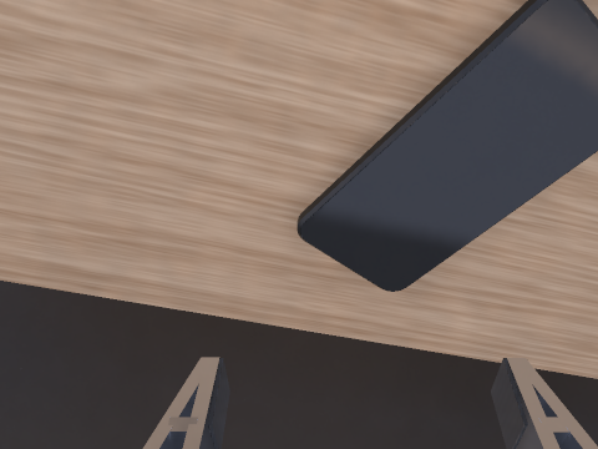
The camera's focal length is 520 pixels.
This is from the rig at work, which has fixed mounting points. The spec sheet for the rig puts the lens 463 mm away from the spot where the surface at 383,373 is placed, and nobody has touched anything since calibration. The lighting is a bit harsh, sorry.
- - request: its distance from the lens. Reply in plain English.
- According to the information above, 463 mm.
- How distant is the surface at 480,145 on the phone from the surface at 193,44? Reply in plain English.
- I get 126 mm.
